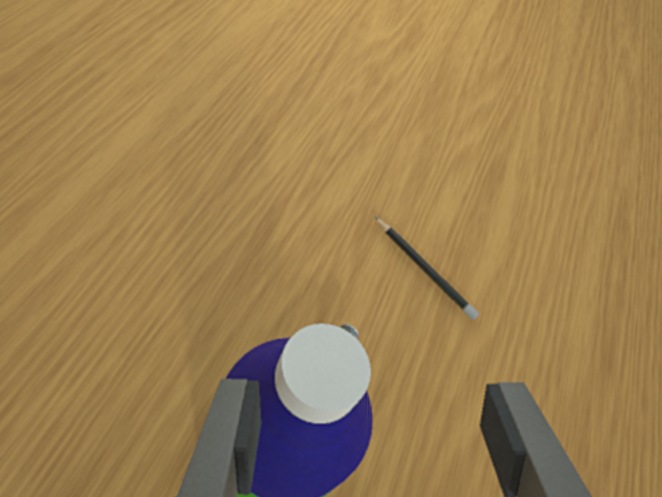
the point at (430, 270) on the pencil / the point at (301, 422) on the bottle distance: 24.1 cm
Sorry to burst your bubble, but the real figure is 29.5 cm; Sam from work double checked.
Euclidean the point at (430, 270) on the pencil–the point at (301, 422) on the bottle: 29.5 cm
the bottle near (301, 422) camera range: 23 cm
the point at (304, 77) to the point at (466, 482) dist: 44.2 cm
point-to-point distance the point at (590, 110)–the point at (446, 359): 44.9 cm
